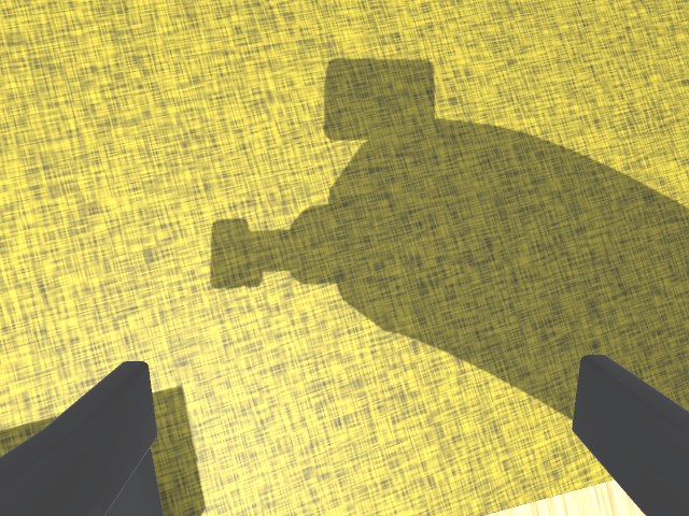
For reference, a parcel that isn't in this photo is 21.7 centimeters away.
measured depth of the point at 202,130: 22.1 centimeters
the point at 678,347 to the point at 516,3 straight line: 22.5 centimeters
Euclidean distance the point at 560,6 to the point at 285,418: 28.8 centimeters
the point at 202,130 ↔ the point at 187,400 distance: 13.5 centimeters
